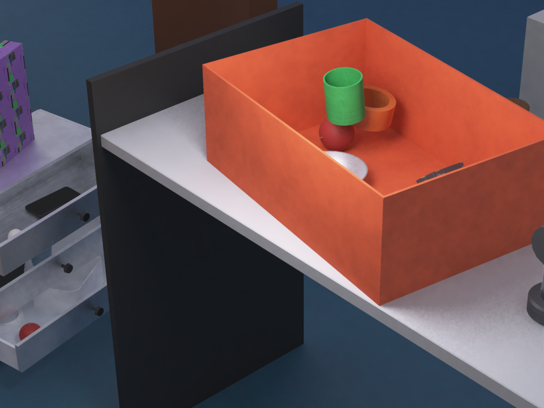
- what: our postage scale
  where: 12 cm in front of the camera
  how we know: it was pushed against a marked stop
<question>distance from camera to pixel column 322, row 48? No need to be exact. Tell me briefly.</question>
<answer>The z-distance from the camera to pixel column 322, row 48 is 266 cm.</answer>
